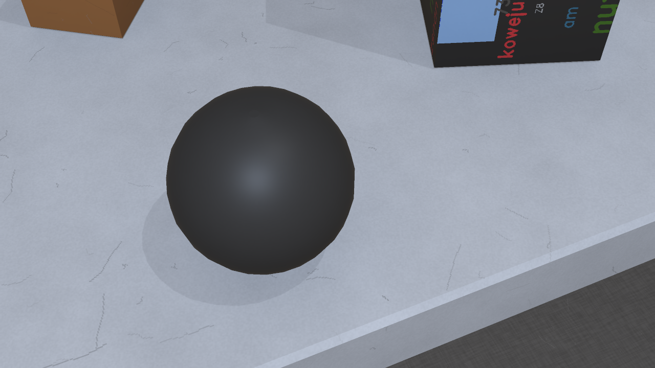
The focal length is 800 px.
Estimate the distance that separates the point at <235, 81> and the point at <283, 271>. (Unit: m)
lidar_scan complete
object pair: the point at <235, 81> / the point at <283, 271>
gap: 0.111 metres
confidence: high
0.111 metres

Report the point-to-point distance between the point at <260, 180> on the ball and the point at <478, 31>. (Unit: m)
Straight line: 0.139 metres.

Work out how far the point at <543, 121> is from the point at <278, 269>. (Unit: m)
It comes to 0.133 metres.

